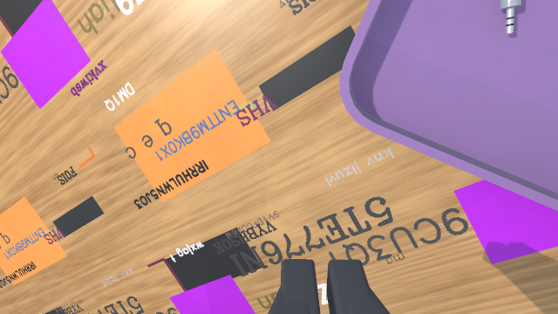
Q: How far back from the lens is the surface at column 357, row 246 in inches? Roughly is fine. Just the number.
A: 10
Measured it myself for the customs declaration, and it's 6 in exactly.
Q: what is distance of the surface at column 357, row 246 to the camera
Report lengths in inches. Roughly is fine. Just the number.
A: 6
